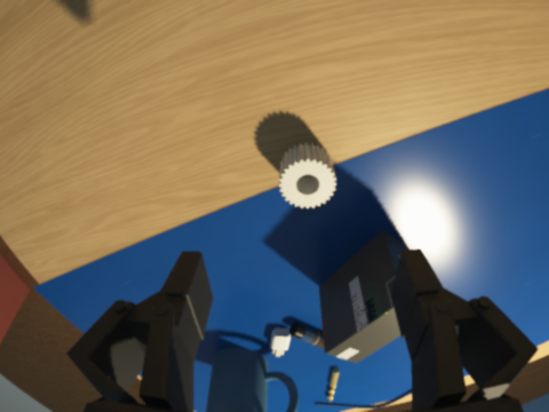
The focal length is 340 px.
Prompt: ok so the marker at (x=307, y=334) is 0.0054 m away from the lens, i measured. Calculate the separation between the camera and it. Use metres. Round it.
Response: About 0.31 m, going by the photo. Is 0.0054 m a typo?

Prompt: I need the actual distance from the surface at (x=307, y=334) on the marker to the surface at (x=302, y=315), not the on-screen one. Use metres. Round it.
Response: 0.02 m

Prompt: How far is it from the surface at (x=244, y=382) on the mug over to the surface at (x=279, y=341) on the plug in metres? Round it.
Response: 0.06 m

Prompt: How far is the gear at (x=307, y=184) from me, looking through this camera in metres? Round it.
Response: 0.21 m

